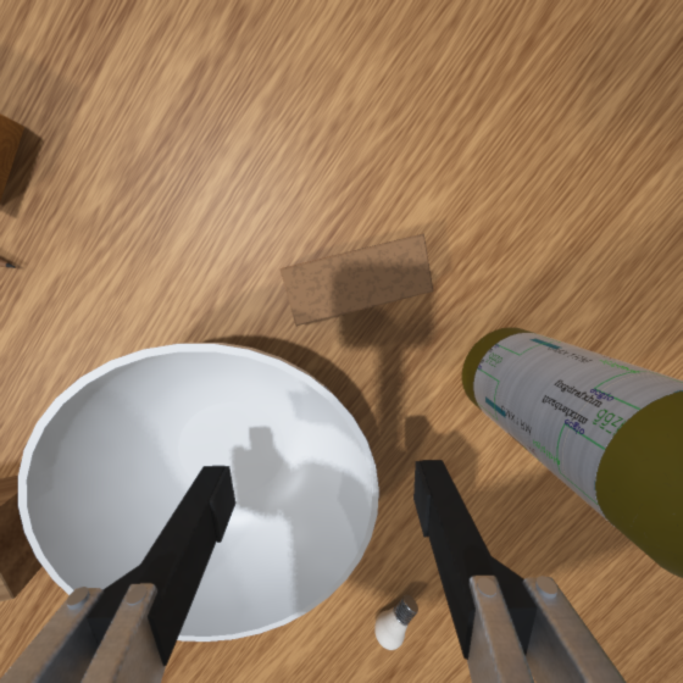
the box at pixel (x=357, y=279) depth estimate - 6 in
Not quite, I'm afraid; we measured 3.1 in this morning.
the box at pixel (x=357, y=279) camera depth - 3.1 in
